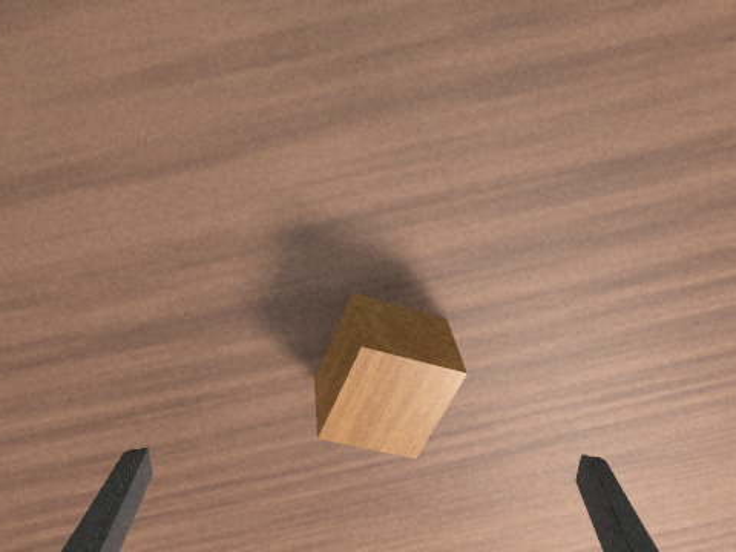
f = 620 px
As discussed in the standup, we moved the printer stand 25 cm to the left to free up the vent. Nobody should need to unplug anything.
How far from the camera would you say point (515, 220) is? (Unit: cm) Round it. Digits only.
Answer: 15
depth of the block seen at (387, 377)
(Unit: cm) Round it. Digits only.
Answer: 15
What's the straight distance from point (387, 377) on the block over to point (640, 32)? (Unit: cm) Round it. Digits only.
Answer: 9
